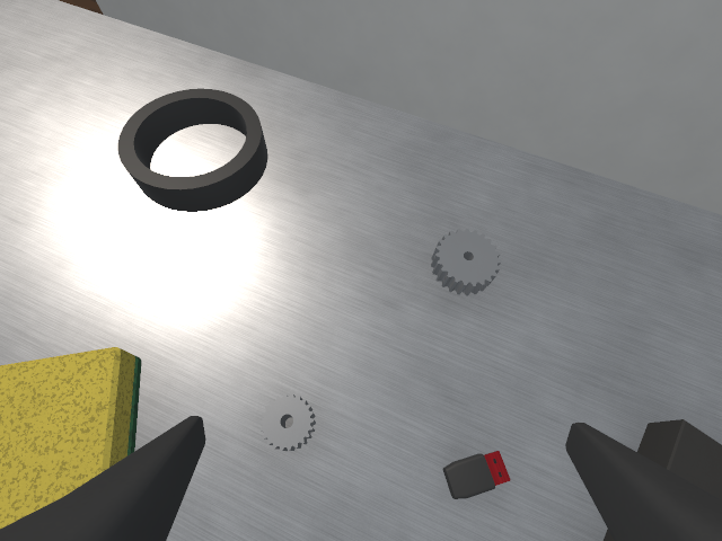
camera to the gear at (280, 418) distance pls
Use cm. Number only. 18.3
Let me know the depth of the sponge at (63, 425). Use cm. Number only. 17
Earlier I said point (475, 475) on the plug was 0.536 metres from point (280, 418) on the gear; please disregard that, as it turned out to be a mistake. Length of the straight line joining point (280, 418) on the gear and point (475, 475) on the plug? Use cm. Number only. 10.1
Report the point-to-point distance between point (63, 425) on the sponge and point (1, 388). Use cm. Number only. 3.9
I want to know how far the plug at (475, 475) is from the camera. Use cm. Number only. 18.3
